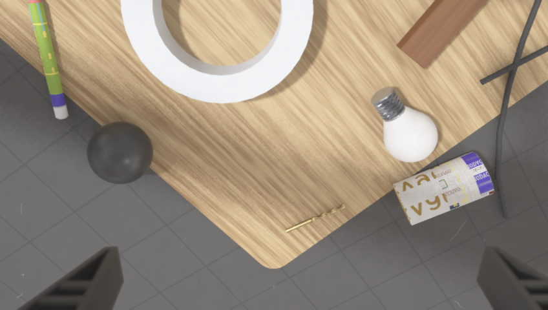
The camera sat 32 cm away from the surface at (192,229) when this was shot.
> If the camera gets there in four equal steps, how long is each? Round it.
8 cm
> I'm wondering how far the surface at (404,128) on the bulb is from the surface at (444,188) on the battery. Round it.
5 cm
